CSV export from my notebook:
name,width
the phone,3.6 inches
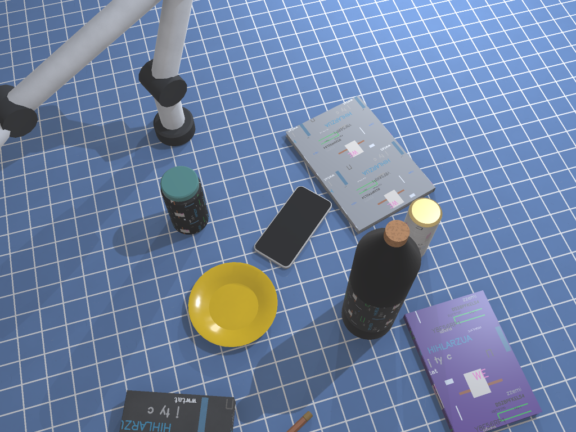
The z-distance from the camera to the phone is 52.4 inches.
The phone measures 3.6 inches across.
